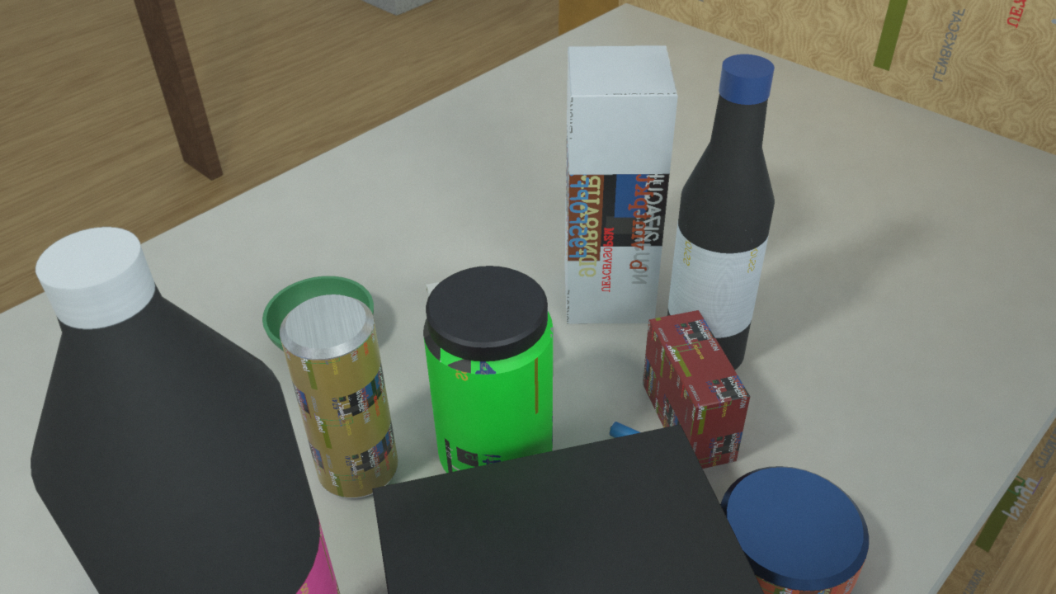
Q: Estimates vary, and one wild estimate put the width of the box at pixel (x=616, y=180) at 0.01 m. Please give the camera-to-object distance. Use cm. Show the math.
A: Physical span ≈ 6.9 cm
Edge pixels: (566, 183), (668, 185)
Span in pixels = √((668 - 566)² + (185 - 183)²) = 102 px
Focal length ≈ 910 px
Depth = focal length · physical span / span in pixels = 910 · 6.9 / 102 = 61.6 cm
